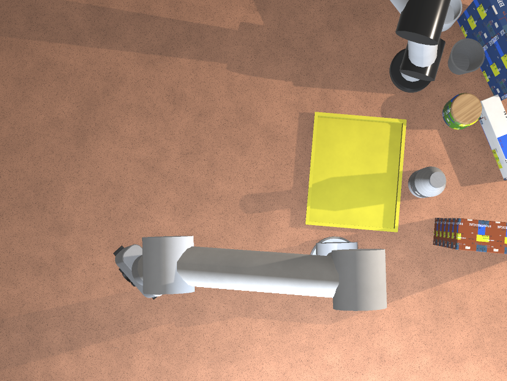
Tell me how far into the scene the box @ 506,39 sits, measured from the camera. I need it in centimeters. ~181 cm
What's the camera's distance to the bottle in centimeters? ~189 cm
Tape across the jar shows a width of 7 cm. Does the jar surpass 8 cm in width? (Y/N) N
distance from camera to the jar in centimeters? ~211 cm
